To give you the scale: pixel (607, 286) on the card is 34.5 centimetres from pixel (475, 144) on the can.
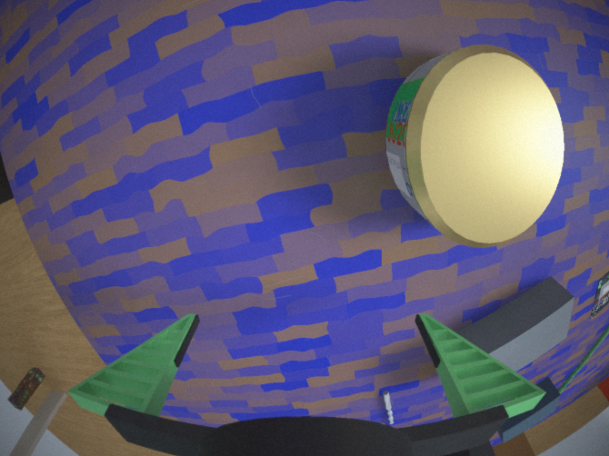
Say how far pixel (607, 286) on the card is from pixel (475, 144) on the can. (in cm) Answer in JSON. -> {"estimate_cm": 34.5}
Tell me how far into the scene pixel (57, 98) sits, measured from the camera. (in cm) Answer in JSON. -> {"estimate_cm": 14.1}
